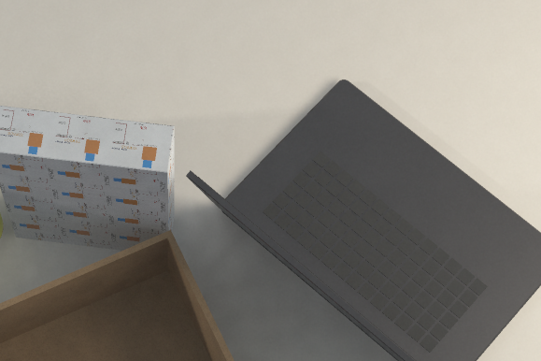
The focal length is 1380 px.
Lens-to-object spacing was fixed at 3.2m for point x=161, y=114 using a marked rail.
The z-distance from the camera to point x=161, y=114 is 3.2m.
